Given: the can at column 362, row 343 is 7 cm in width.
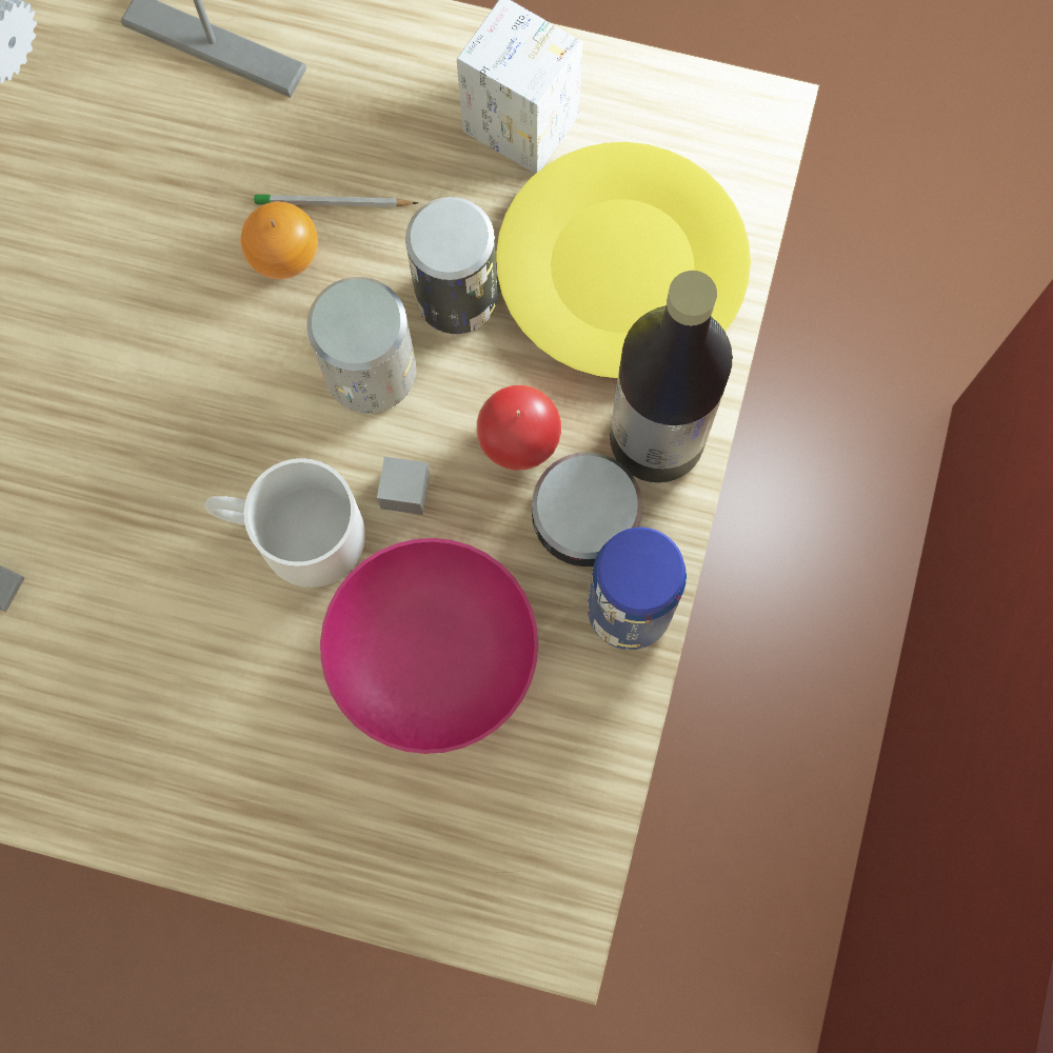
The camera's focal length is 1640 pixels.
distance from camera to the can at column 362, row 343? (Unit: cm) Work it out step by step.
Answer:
True span = 7.0 cm, as given
Edges: (314, 355), (409, 334)
Apparent span = sqrt((409 - 314)^2 + (355 - 334)^2) = 97 px
Depth = focal length * true span / apparent span = 1640 * 7.0 / 97 = 118.4 cm
